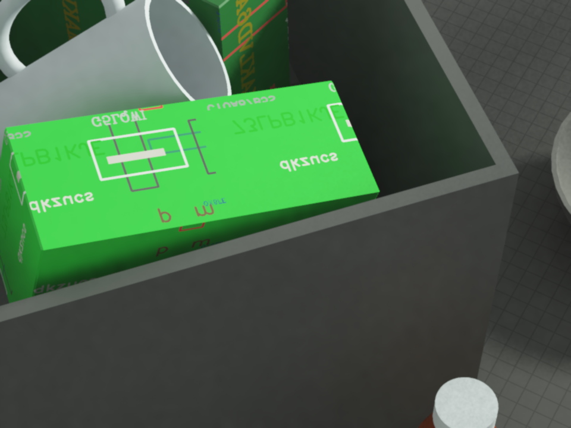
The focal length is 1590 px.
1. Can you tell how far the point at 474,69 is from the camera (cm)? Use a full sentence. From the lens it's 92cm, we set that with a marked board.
Seen from the camera, the point at 474,69 lies at a depth of 92 cm.
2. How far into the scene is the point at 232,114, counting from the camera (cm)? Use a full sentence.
Along the camera's viewing axis, the point at 232,114 is 63.9 cm out.
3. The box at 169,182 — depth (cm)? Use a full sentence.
The distance from the camera to the box at 169,182 is 61.4 cm.
